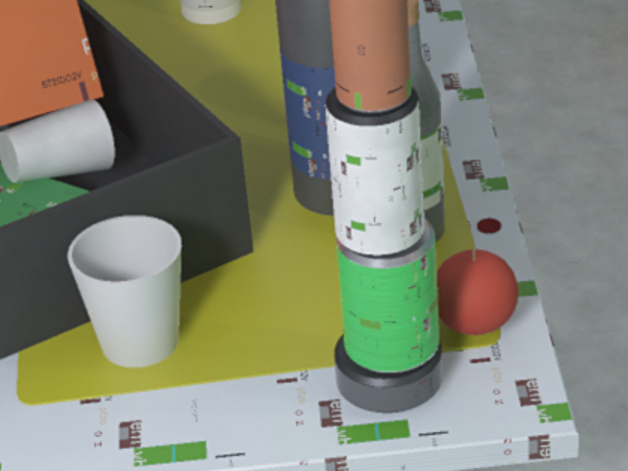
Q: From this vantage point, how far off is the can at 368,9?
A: 119.7 centimeters.
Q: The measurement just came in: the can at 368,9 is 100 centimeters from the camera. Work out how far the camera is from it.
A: It's 100 centimeters.
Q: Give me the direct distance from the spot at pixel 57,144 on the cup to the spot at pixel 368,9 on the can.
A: 40.7 centimeters
